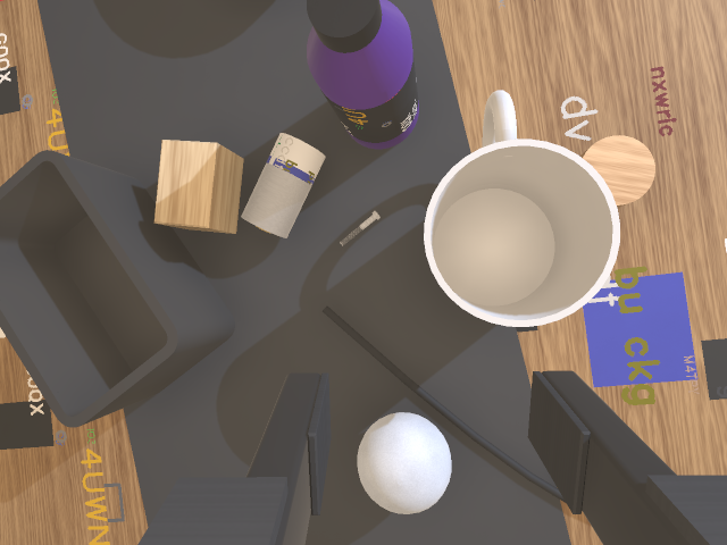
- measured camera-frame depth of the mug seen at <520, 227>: 286 millimetres
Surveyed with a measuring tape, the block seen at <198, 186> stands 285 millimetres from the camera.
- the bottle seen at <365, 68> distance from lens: 208 millimetres
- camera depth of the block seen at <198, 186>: 285 millimetres
